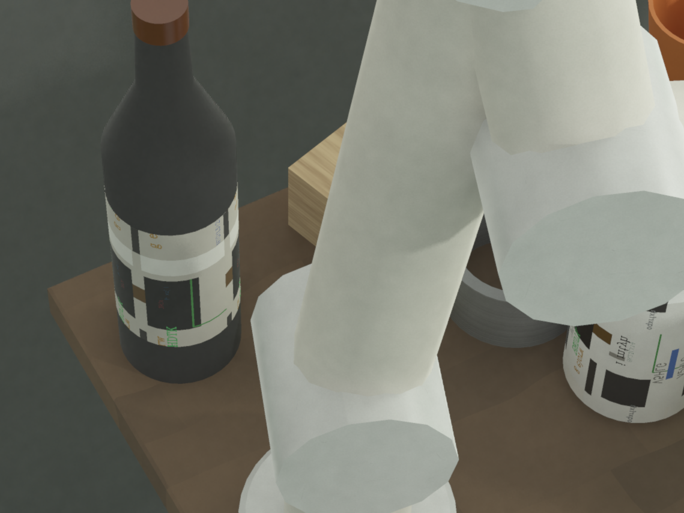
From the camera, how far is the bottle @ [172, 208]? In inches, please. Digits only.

51.9

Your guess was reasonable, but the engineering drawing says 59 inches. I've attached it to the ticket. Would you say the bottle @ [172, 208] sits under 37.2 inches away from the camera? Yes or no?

no

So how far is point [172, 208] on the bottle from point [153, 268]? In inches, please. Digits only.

2.6

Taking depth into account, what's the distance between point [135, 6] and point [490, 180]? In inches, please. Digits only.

12.7

